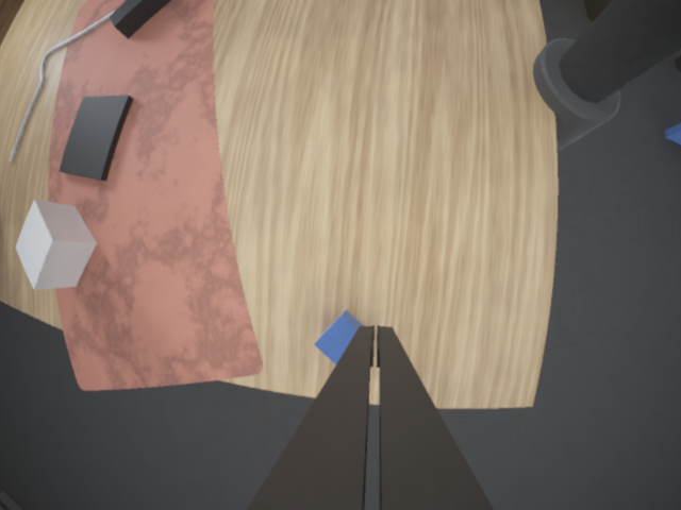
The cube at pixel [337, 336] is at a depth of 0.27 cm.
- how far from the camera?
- It looks closer to 21.4 cm, so I'd double-check that 0.27 cm.
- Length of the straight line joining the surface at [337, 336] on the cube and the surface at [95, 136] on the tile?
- 31.9 cm
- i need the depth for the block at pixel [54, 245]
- 21.7 cm
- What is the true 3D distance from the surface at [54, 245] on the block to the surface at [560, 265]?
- 134.4 cm
